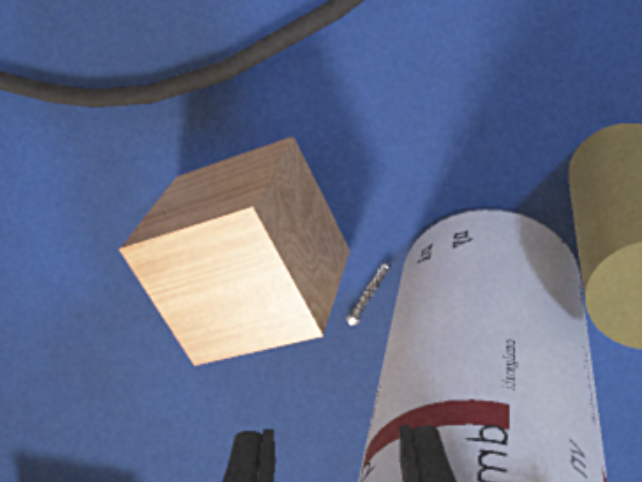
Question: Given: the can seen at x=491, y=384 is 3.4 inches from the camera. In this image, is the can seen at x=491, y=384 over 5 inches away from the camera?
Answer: nope

